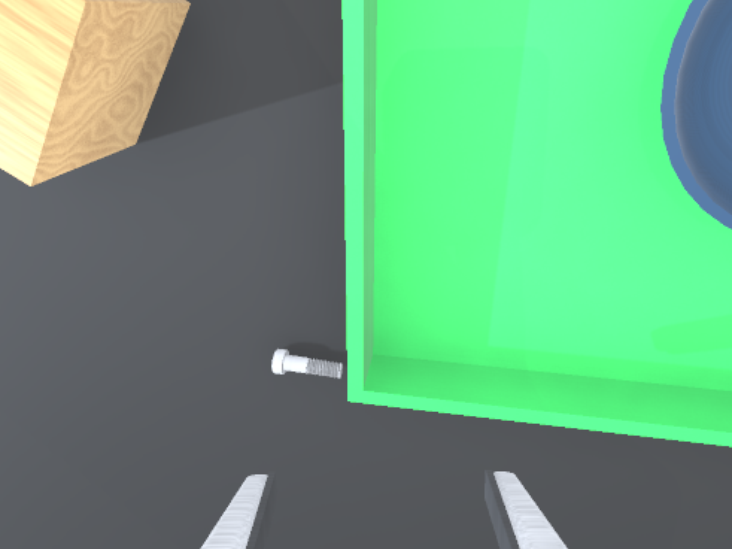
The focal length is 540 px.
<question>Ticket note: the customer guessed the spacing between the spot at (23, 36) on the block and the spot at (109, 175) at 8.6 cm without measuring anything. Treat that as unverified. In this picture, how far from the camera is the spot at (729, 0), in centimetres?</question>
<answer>12.6</answer>
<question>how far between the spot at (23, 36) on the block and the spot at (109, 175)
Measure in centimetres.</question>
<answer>7.1</answer>
